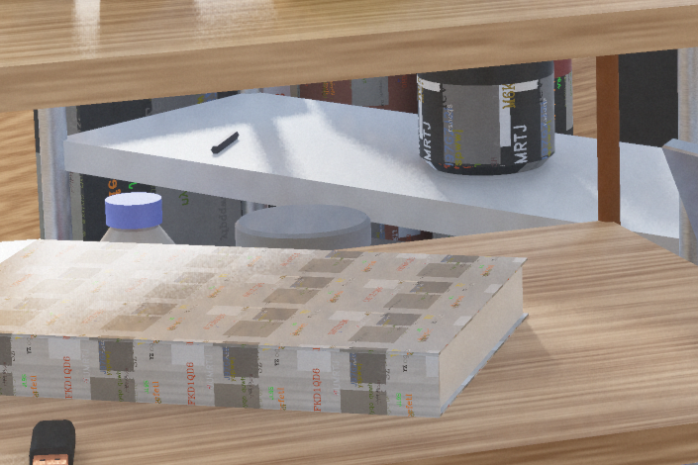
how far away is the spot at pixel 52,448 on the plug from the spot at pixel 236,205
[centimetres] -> ~87.5cm
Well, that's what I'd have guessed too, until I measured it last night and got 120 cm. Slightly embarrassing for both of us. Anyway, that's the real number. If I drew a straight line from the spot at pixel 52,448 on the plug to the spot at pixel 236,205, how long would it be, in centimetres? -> 120cm
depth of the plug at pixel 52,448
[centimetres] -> ~158.3cm
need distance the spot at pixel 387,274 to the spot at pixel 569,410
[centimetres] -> ~18.8cm
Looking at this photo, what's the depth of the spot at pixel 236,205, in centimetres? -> ~277.5cm
